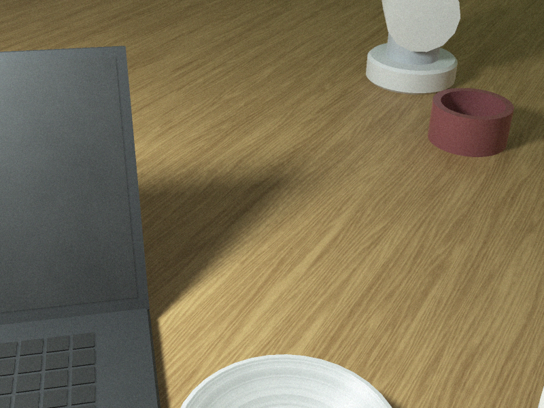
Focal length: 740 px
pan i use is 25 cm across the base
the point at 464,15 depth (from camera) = 135 cm
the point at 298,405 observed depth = 53 cm
